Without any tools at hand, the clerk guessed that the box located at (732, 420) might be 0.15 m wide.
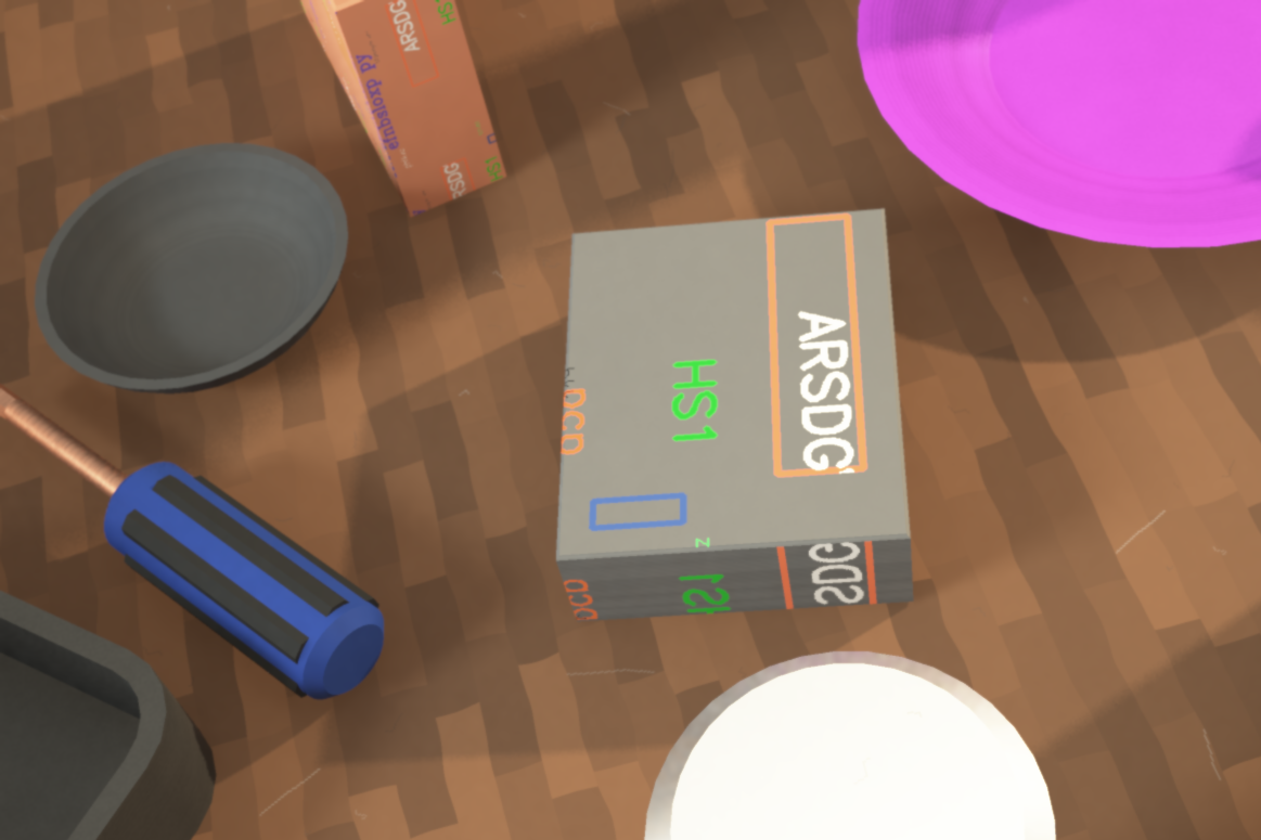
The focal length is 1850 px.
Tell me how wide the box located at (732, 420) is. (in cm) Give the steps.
Distance from the camera: about 40.4 cm
Edge pixels: (562, 430), (899, 404)
Apparent size = sqrt((899 - 562)^2 + (430 - 404)^2) = 338 px
Physical size = distance from the camera * apparent size / focal length = 40.4 * 338 / 1850 = 7.4 cm
